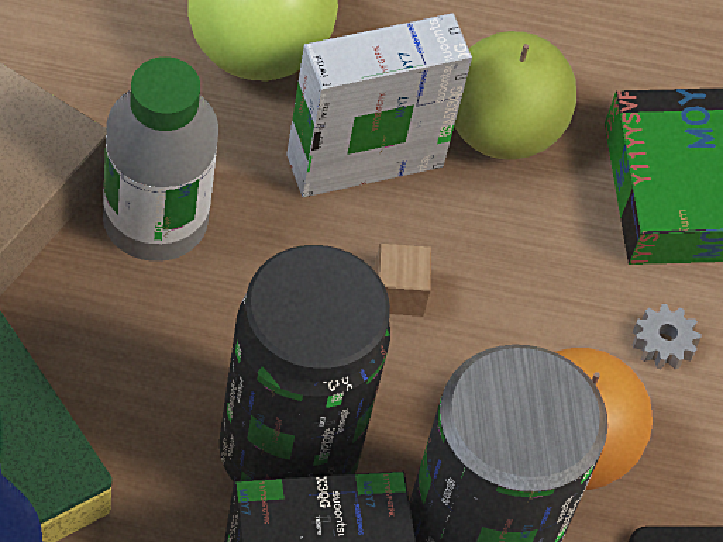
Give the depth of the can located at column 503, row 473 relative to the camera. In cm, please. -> 93.5
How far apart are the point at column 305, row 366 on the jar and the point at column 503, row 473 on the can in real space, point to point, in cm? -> 8.8
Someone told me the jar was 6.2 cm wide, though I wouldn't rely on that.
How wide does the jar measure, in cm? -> 6
